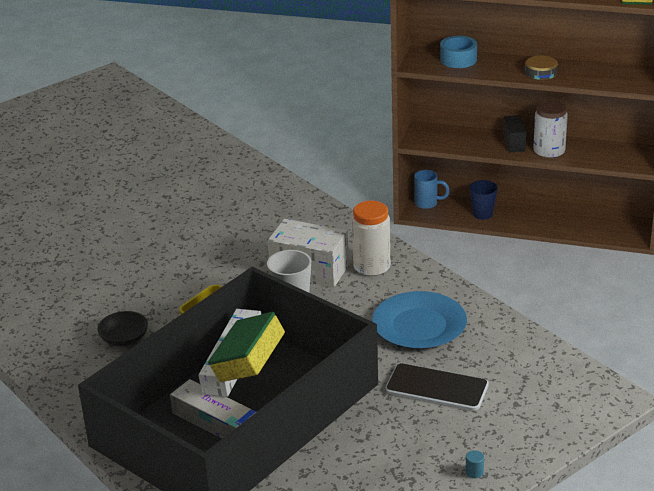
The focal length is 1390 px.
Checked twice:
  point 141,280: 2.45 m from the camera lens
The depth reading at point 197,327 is 2.19 m.
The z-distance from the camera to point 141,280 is 2.45 m.
